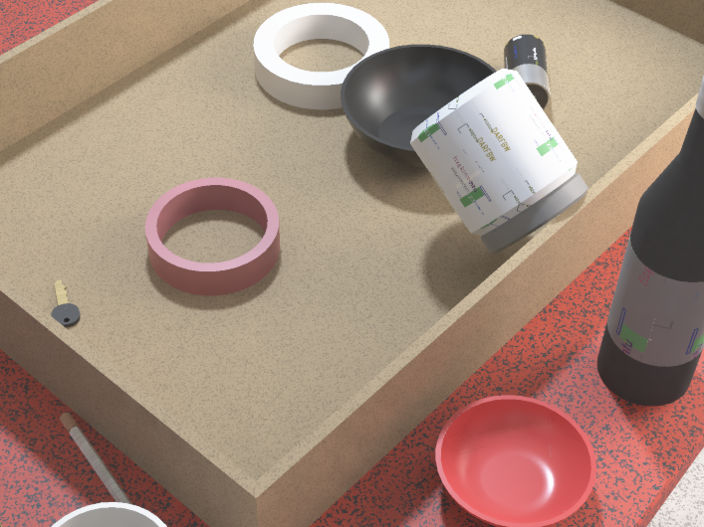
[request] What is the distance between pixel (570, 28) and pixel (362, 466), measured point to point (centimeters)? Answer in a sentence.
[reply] As the crow flies, pixel (570, 28) to pixel (362, 466) is 48 cm.
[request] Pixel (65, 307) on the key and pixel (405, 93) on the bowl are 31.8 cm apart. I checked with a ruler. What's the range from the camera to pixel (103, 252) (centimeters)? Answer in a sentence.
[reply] Pixel (103, 252) is at a depth of 85.1 cm.
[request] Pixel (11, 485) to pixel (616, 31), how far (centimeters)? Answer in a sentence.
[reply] Measured point to point, pixel (11, 485) and pixel (616, 31) are 62 cm apart.
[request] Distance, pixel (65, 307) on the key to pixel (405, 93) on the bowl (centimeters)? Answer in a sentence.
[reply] The Euclidean distance from pixel (65, 307) on the key to pixel (405, 93) on the bowl measures 31.8 cm.
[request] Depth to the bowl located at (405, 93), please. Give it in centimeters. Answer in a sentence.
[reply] Relative to the camera, the bowl located at (405, 93) sits at a depth of 95.7 cm.
